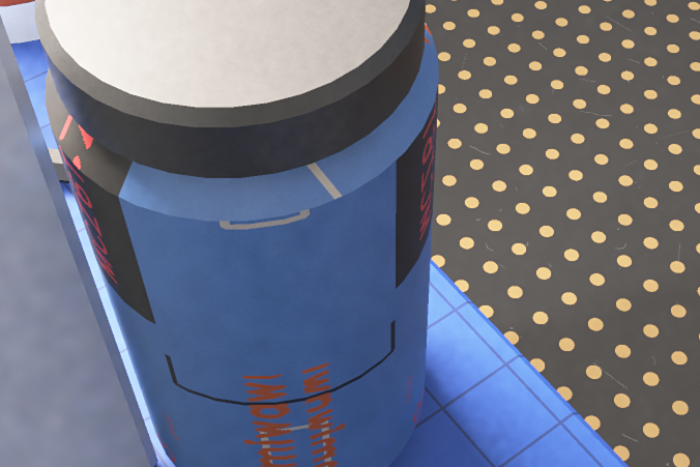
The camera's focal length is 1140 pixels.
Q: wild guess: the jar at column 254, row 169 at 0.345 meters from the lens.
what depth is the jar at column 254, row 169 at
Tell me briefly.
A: The distance between the lens and the jar at column 254, row 169 is 0.168 meters.
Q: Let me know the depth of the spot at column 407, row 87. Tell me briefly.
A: The spot at column 407, row 87 has a depth from the camera of 0.177 meters.
